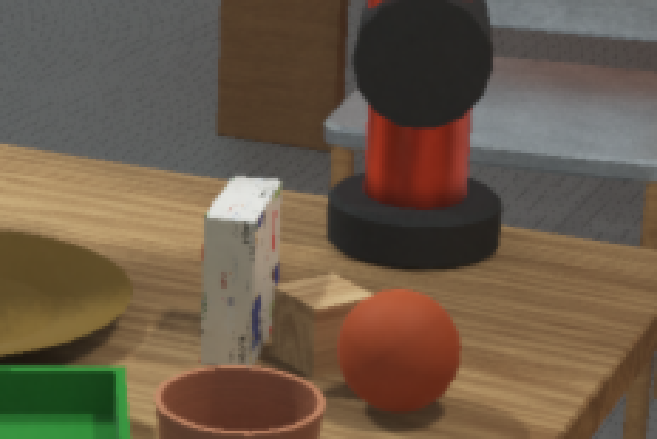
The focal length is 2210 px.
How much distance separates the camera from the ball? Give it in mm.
The distance between the lens and the ball is 1171 millimeters.

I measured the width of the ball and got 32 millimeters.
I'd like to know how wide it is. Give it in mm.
The span of the ball from edge to edge is 32 millimeters.

